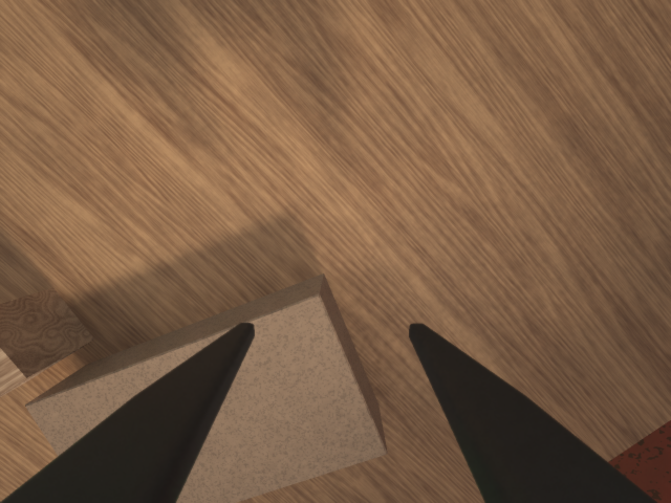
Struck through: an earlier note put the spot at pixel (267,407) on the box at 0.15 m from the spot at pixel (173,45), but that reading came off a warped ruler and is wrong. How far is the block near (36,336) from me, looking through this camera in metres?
0.161 m

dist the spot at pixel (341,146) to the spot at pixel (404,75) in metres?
0.05 m

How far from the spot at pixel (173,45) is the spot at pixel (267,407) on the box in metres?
0.199 m

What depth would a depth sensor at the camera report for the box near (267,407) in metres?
0.151 m

